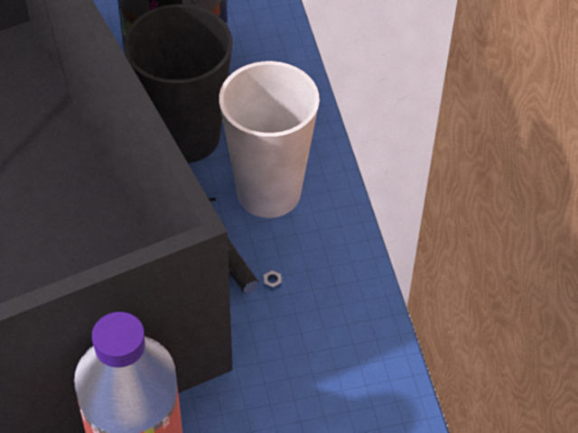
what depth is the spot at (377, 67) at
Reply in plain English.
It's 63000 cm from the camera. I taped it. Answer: That 63000 cm doesn't fit this picture. I'd estimate 217.7 cm.
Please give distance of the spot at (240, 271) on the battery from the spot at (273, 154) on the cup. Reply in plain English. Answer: Estimated: 9.3 cm.
